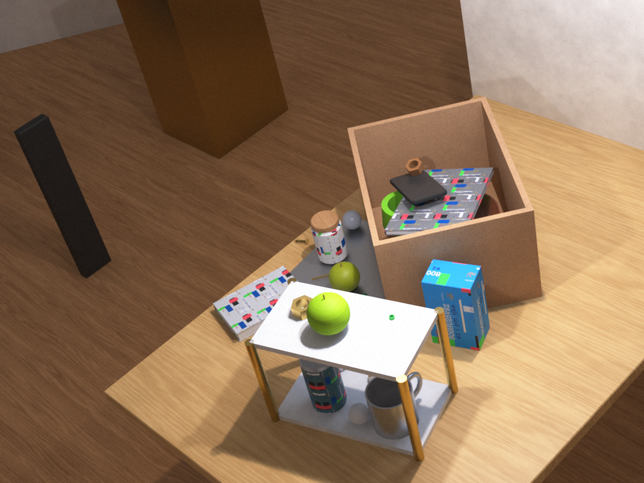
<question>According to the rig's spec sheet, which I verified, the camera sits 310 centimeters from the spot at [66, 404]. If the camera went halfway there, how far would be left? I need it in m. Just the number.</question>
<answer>1.55</answer>
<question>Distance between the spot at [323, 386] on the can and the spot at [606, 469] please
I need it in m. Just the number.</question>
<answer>0.98</answer>
